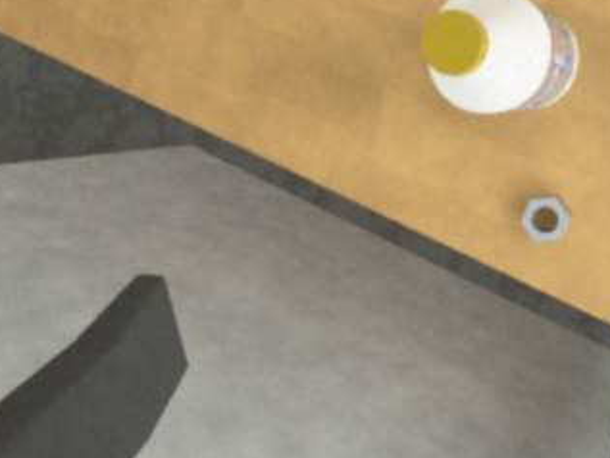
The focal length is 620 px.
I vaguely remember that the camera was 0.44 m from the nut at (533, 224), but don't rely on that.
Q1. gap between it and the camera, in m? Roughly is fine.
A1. It's 0.45 m away.

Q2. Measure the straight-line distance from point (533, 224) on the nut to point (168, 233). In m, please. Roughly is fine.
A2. I get 0.86 m.

